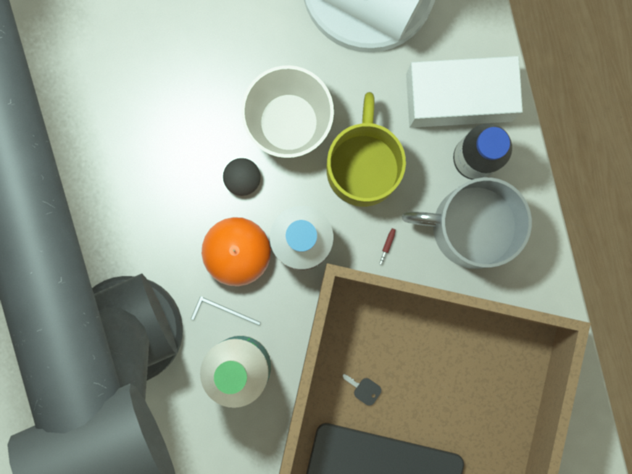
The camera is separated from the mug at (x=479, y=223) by 56.2 inches.
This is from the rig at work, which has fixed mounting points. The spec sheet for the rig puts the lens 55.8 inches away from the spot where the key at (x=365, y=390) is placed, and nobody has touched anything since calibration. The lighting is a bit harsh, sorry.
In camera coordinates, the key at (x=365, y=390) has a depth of 55.8 inches.
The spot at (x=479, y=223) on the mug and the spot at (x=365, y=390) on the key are 8.3 inches apart.
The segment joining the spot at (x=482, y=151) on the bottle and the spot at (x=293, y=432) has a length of 12.7 inches.
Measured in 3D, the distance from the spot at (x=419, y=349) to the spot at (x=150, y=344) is 11.7 inches.
